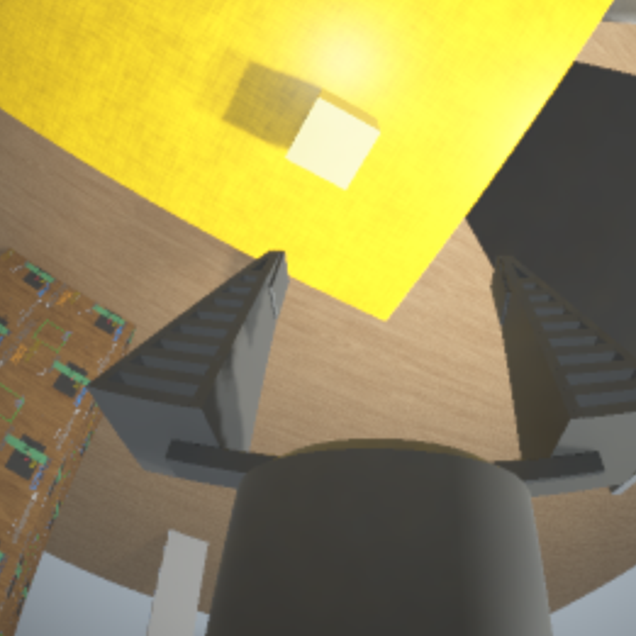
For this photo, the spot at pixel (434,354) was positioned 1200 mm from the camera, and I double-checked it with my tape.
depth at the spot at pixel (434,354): 1200 mm.
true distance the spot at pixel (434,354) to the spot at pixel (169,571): 1575 mm.
